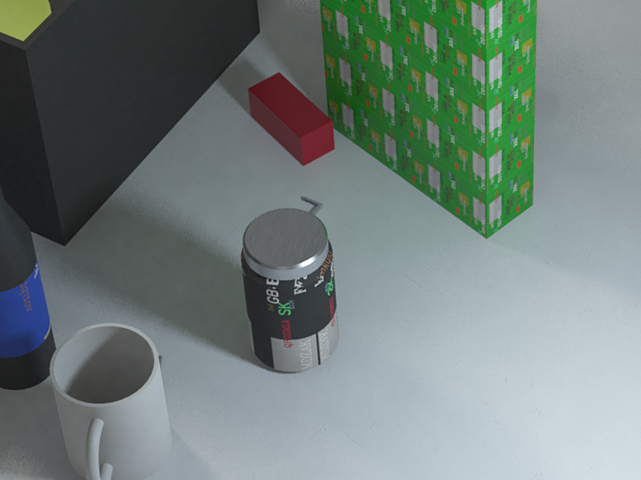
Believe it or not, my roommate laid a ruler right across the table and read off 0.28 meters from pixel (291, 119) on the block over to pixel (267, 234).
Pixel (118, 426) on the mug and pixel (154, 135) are 0.44 meters apart.
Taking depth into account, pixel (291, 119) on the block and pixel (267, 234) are 0.28 meters apart.
